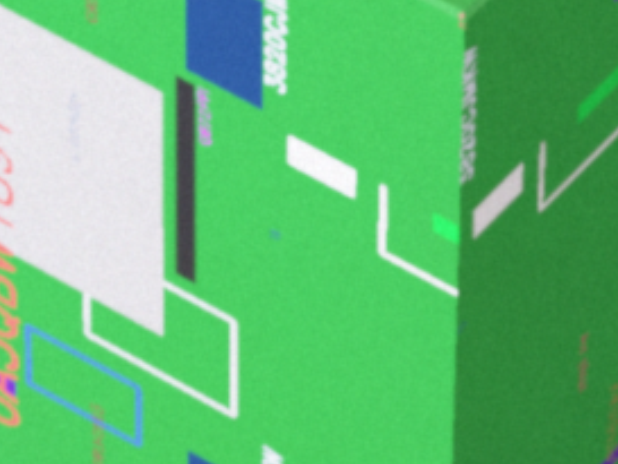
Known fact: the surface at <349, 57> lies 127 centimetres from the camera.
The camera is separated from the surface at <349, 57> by 127 centimetres.
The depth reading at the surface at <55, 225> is 134 centimetres.
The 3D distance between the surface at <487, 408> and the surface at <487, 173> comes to 5 centimetres.
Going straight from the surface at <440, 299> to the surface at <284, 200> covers 3 centimetres.
